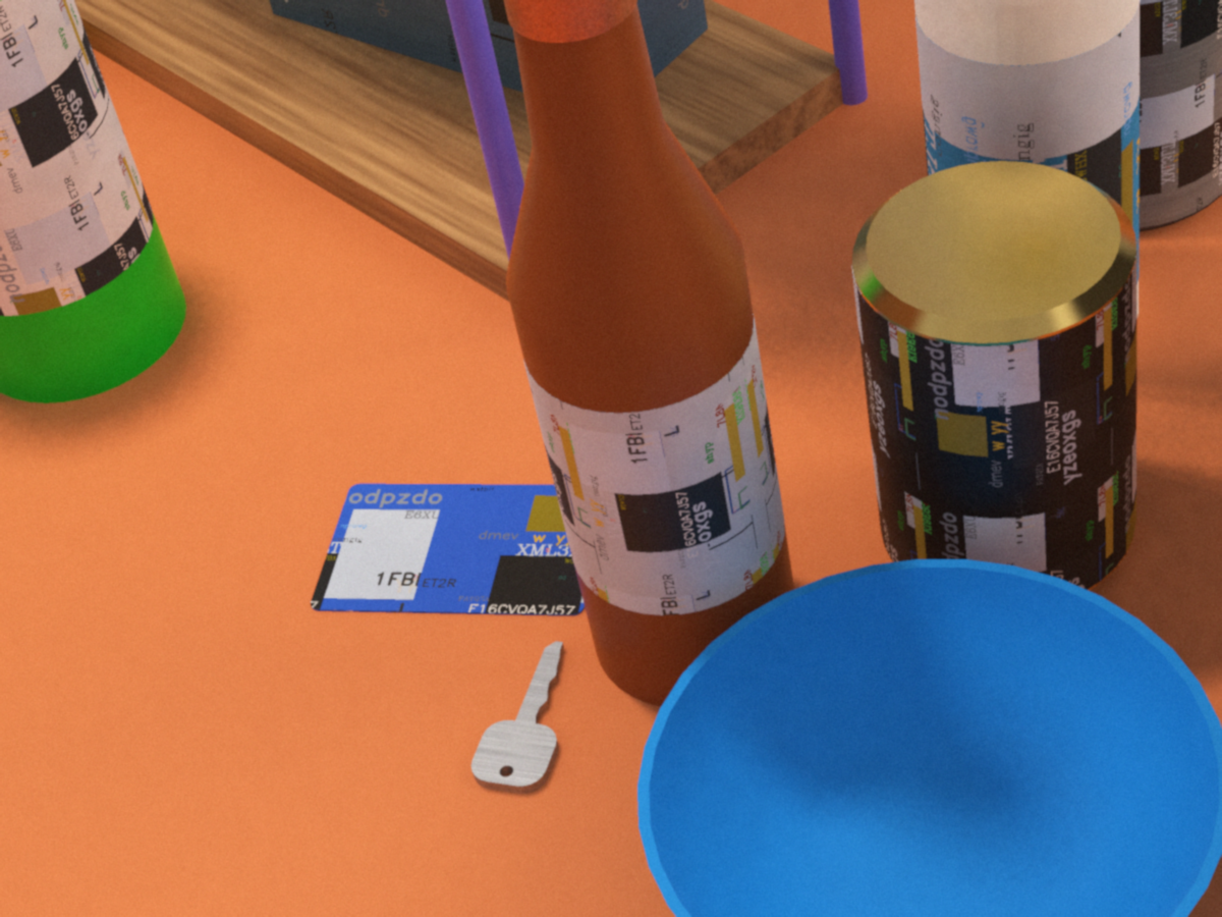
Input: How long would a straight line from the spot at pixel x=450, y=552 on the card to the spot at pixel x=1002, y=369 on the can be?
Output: Approximately 0.199 meters.
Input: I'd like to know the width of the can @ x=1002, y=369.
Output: Approximately 0.072 meters.
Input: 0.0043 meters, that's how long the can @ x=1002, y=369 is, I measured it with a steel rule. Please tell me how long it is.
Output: About 0.11 meters, going by the photo. Is 0.0043 meters a typo?
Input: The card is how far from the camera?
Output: Approximately 0.697 meters.
